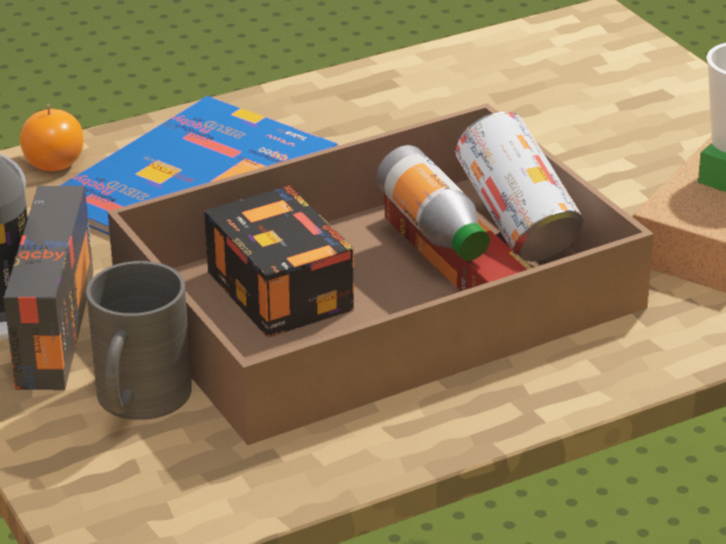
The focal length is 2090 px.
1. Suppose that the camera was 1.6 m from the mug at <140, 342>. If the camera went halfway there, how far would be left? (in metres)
0.8 m
